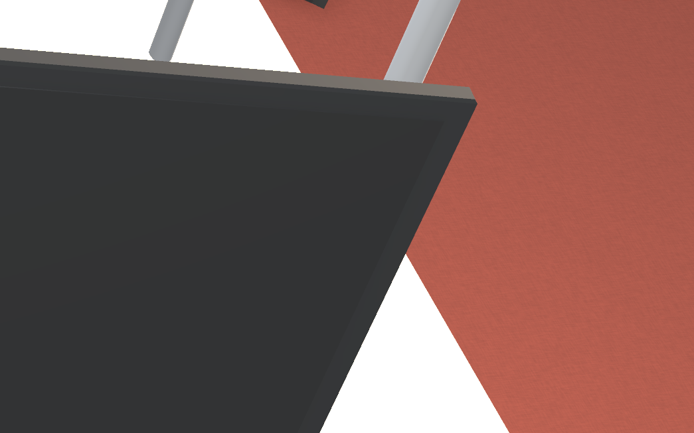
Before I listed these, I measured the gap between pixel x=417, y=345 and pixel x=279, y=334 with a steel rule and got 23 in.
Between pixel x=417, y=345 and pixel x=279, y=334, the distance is 23 in.
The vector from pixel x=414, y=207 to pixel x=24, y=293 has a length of 5 in.
